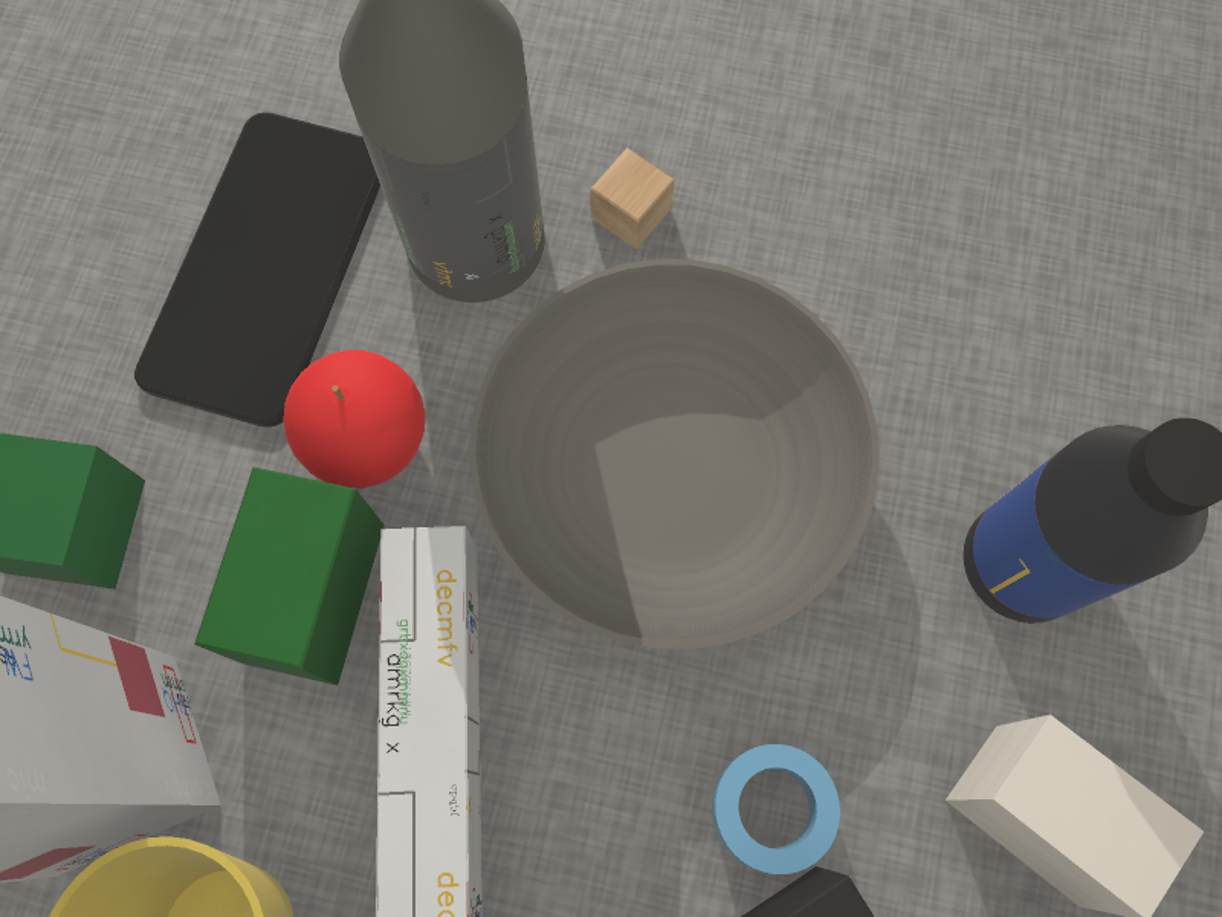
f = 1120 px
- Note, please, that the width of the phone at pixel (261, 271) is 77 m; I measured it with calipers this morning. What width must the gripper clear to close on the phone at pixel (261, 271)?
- Roughly 77 millimeters. The 77 m figure must have the wrong number or unit.
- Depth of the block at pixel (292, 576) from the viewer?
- Looks like 444 millimeters.
